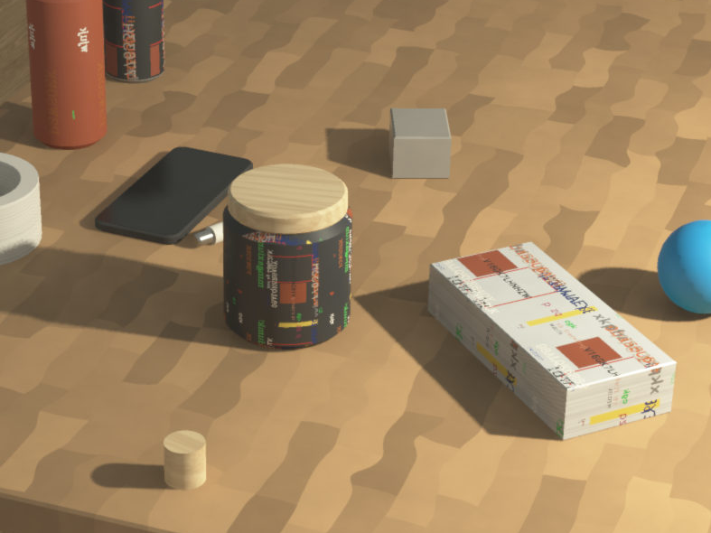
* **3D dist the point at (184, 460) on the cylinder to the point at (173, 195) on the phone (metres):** 0.4
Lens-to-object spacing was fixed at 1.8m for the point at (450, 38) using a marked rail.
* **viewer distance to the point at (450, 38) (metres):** 1.8
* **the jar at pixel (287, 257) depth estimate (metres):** 1.3
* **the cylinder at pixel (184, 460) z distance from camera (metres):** 1.2
